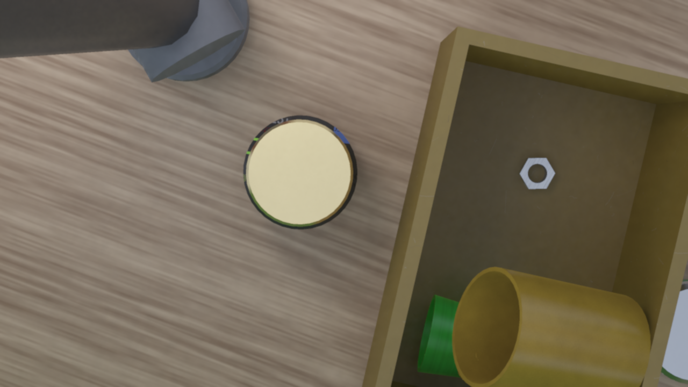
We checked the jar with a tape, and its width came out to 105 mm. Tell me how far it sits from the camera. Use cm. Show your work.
Actual size: about 10.5 cm (your figure)
Endpoints: (249, 197), (351, 146)
Apparent size = sqrt((351 - 249)^2 + (197 - 146)^2) = 114 px
Focal length: about 1340 px
Distance = focal length * actual size / apparent size = 1340 * 10.5 / 114 = 123.4 cm
